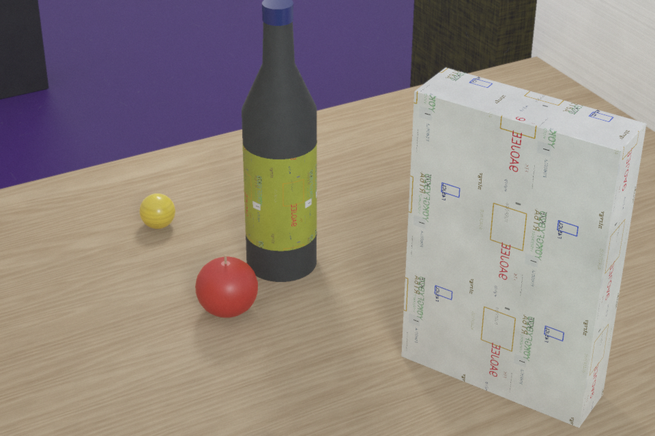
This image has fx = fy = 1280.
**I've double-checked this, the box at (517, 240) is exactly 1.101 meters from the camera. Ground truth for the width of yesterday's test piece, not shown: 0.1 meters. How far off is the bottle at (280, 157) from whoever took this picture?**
1.269 meters

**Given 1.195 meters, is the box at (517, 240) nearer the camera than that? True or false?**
true

